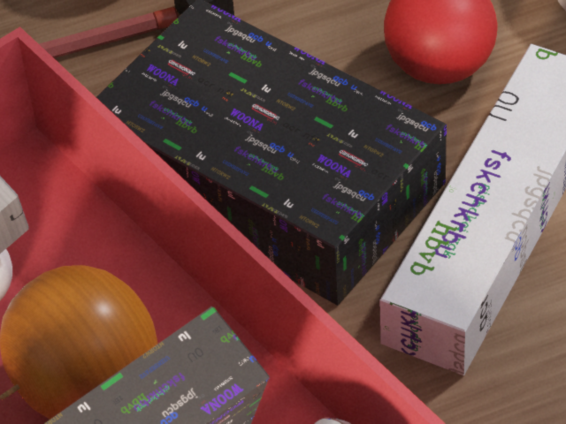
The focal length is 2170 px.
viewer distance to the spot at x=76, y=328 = 1006 mm.
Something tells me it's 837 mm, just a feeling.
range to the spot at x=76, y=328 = 1006 mm.
